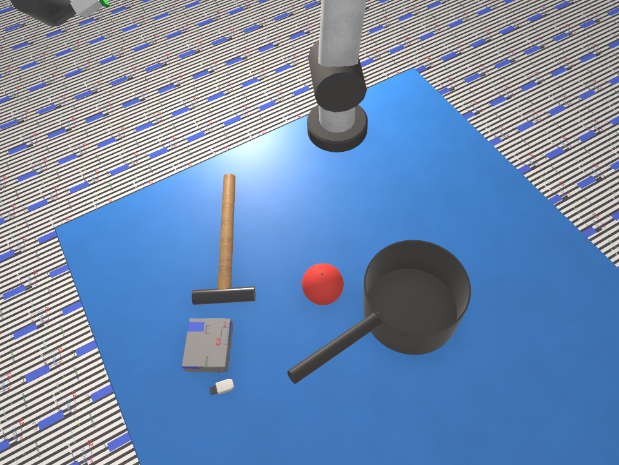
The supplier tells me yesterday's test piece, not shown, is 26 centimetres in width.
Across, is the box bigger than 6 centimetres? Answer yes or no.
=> Yes
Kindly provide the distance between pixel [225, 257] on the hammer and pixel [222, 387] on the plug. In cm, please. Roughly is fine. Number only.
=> 24
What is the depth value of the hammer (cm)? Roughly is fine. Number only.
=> 99
